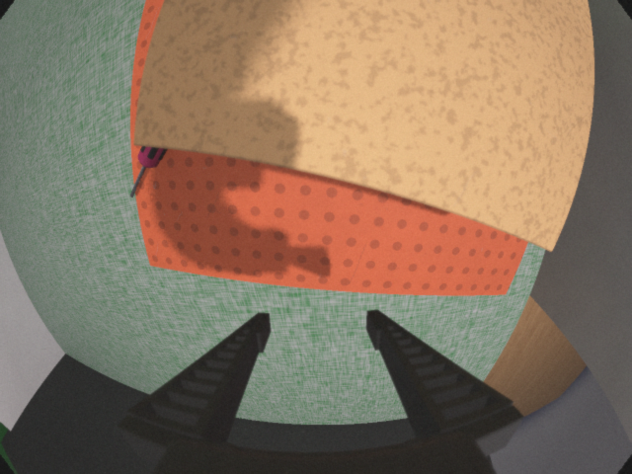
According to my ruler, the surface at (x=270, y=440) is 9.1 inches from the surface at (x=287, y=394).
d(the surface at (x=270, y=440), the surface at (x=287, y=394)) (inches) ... 9.1
